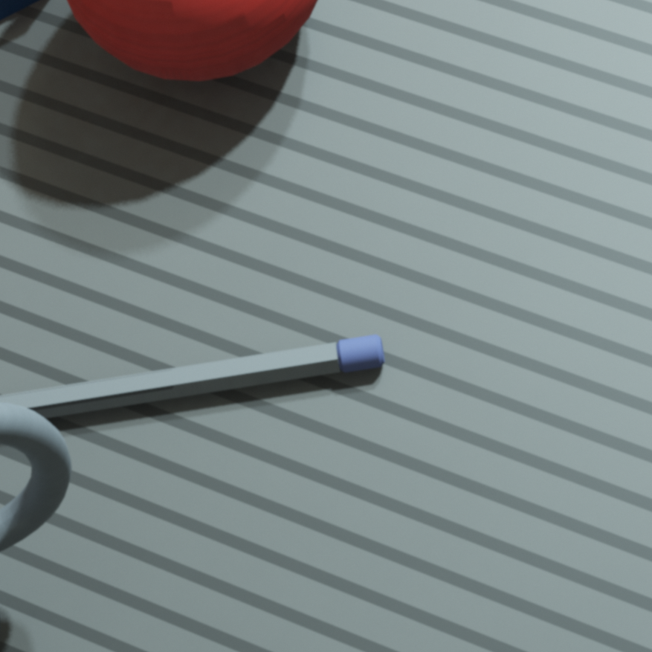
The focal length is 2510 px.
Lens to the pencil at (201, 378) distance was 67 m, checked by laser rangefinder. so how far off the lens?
Roughly 67 cm. The 67 m figure must have the wrong number or unit.
